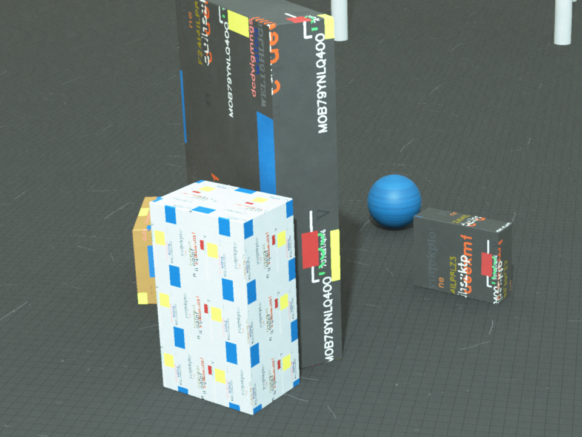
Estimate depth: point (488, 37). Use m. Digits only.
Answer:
2.226
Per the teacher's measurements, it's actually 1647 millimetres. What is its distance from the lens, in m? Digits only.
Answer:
1.647
